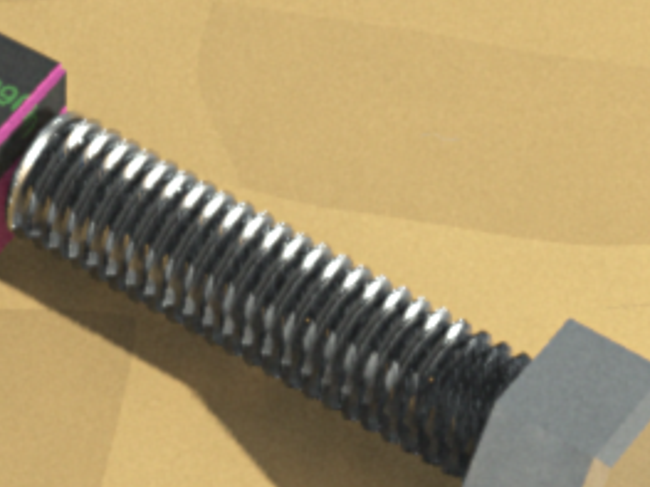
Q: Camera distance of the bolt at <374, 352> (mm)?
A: 667 millimeters.
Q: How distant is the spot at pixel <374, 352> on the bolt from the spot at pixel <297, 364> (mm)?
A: 13 millimeters.
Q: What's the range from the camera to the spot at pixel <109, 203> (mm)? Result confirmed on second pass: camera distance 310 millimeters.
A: 310 millimeters.
